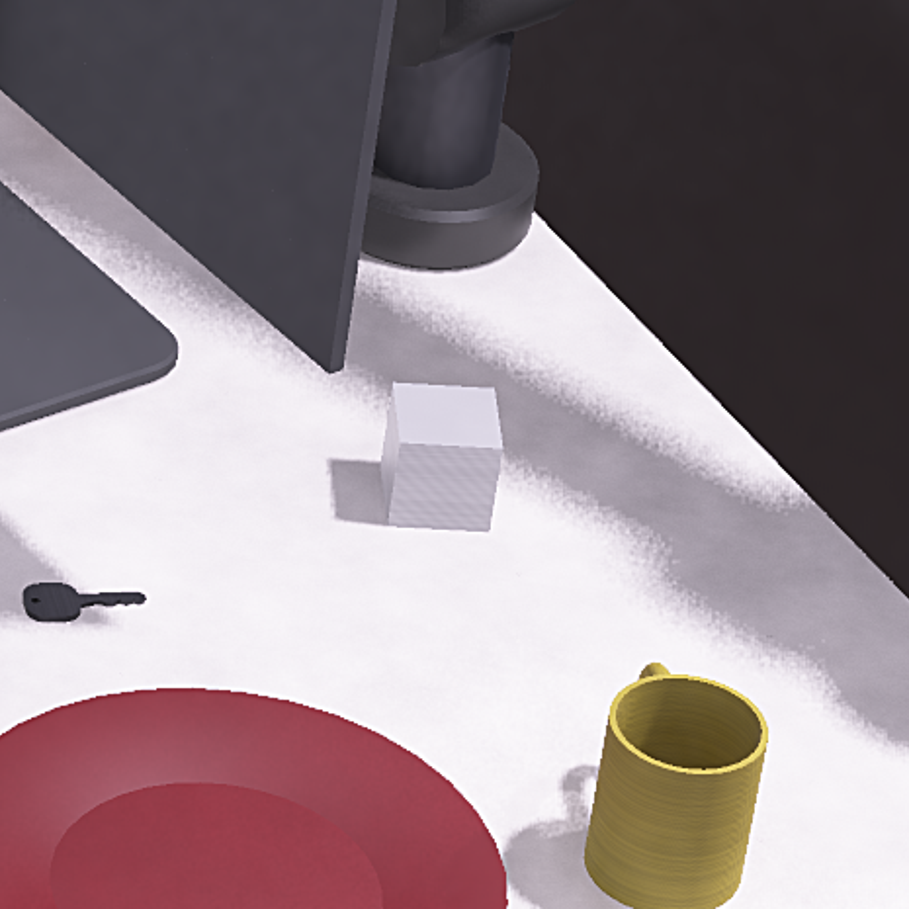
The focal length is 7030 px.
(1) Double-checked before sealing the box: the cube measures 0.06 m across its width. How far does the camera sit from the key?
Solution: approx. 3.51 m
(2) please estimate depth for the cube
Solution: approx. 3.59 m
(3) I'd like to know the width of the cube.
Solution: 0.06 m
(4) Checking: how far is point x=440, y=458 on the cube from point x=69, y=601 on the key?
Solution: approx. 0.21 m
